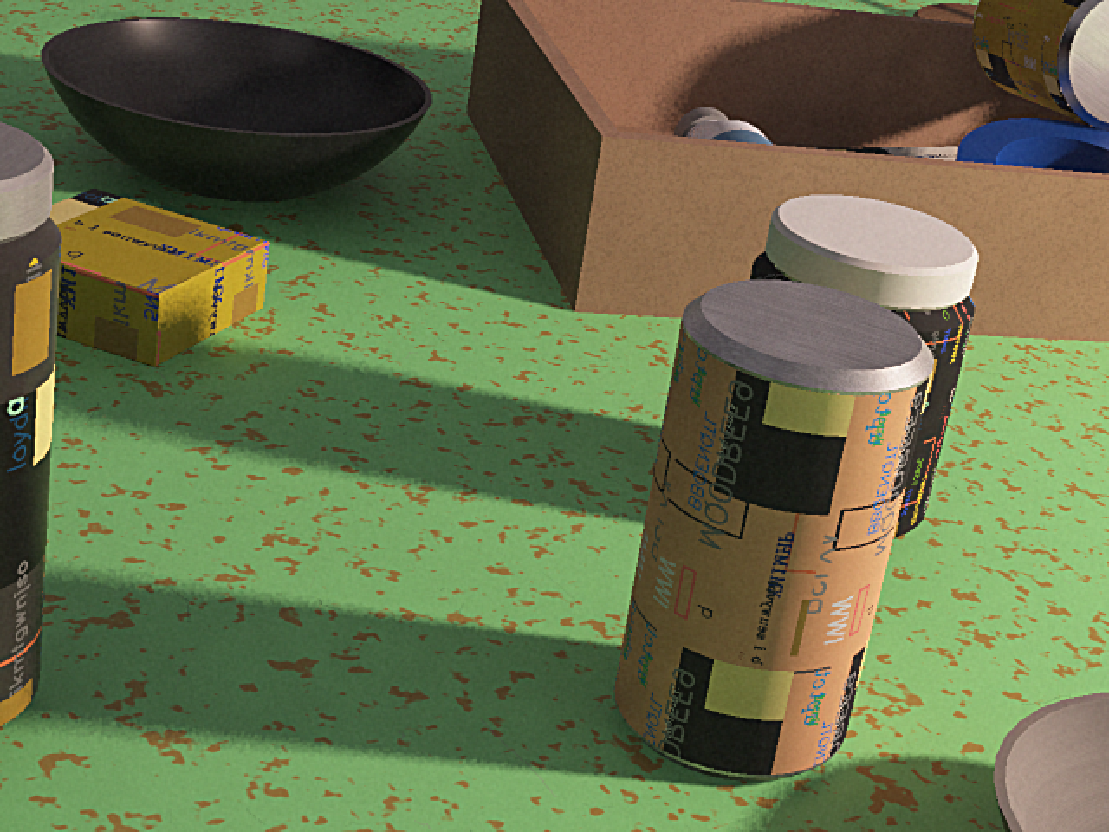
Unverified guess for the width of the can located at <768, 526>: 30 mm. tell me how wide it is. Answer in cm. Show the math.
Distance from the camera ~ 53.6 cm
Opposite edges: (649, 507), (888, 555)
Size in pixels = sqrt((888 - 649)**2 + (555 - 507)**2) = 244 px
Focal length ~ 2050 px
Real size = distance from the camera * size in pixels / focal length = 53.6 * 244 / 2050 = 6.4 cm
